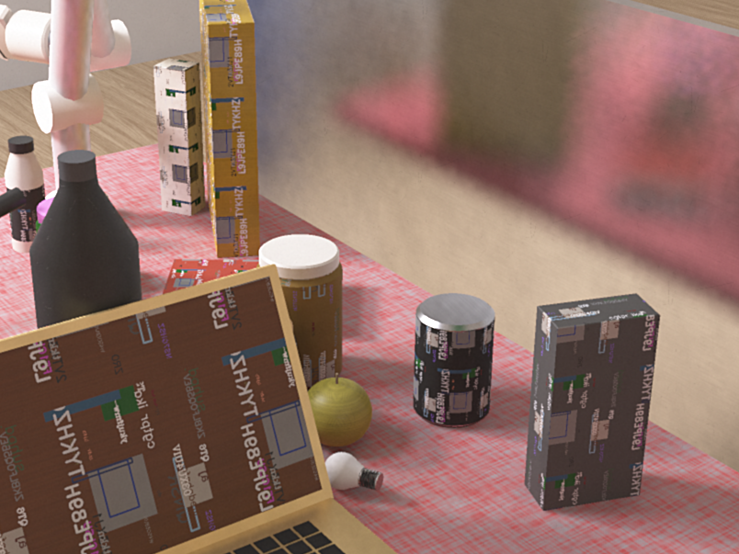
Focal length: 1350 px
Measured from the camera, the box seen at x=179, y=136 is 1.698 meters away.
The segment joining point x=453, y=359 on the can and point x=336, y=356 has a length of 0.147 meters.
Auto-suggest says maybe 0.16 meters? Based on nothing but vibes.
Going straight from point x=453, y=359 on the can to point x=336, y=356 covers 0.147 meters.
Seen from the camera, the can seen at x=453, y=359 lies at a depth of 1.251 meters.
